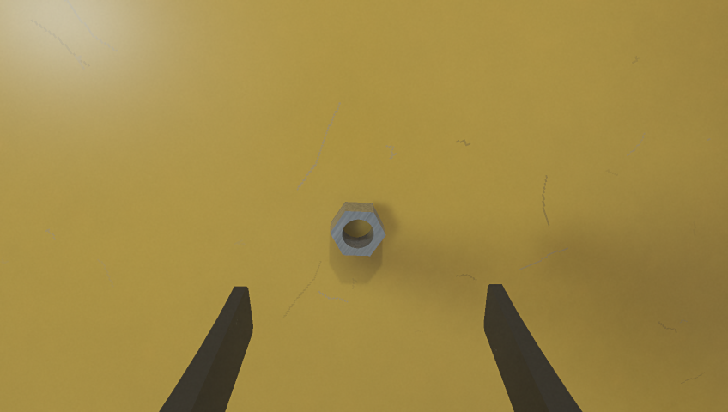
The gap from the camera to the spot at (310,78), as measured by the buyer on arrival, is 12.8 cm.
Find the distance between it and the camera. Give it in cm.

12.8 cm

